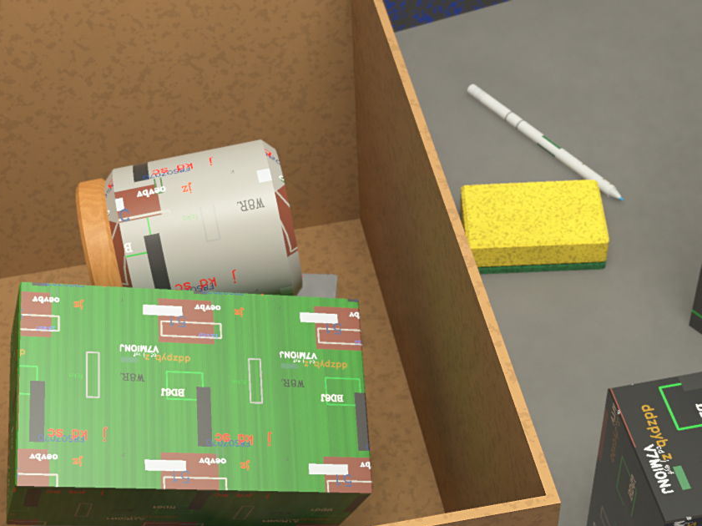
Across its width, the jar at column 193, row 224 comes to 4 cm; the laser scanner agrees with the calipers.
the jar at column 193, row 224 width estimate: 4 cm
